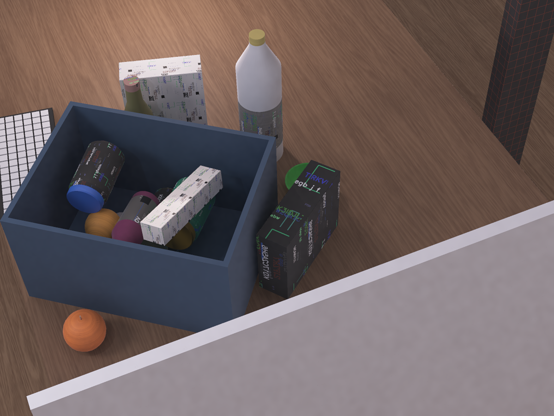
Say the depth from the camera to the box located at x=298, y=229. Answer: 1.62 meters
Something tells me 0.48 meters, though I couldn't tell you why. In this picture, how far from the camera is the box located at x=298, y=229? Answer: 1.62 meters
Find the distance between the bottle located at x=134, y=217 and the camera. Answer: 1.66 meters
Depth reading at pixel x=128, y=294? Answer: 1.63 meters
